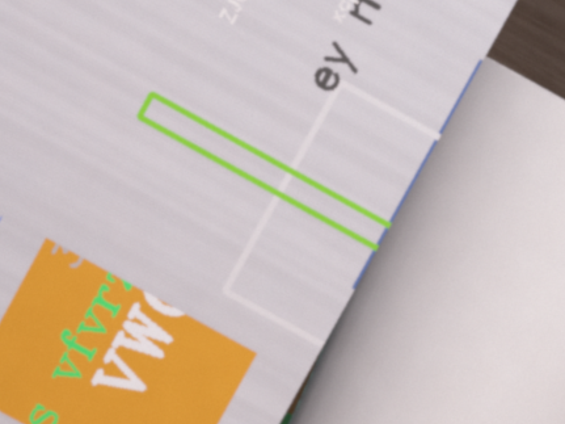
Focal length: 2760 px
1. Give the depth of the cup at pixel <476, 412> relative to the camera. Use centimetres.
45.4 centimetres
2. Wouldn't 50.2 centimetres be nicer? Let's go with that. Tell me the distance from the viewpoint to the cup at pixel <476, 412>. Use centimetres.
45.4 centimetres
